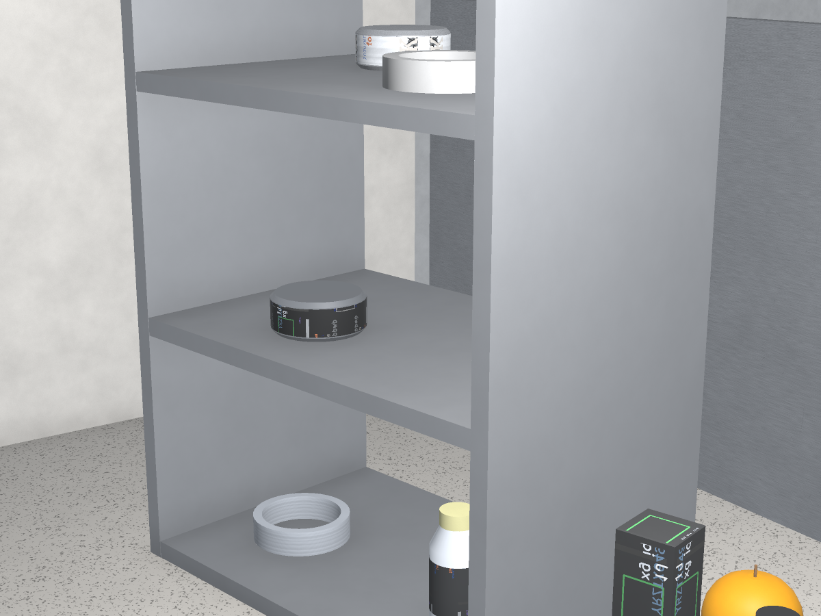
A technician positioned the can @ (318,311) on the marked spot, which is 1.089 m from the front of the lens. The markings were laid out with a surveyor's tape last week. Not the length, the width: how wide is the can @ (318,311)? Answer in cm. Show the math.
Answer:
Depth ≈ 108.9 cm (your figure)
Edges: (270, 312), (366, 309)
Apparent size = √((366 − 270)² + (312 − 309)²) = 96 px
Focal length ≈ 1360 px
True size = depth × apparent size / focal length = 108.9 × 96 / 1360 = 7.7 cm
